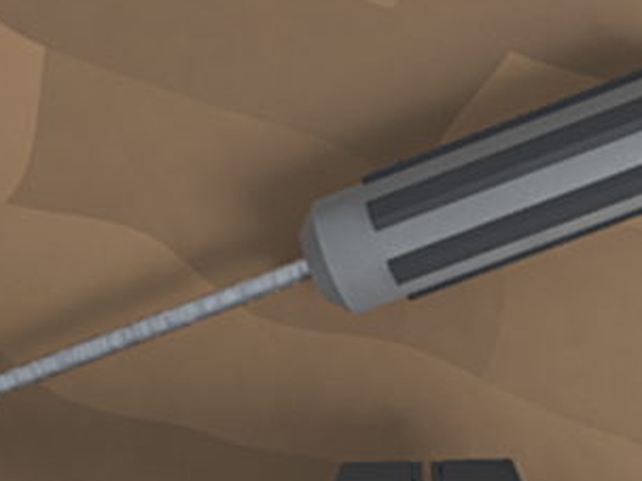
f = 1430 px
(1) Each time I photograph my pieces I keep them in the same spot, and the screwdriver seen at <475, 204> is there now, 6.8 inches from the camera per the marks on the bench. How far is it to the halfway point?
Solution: 3.4 inches
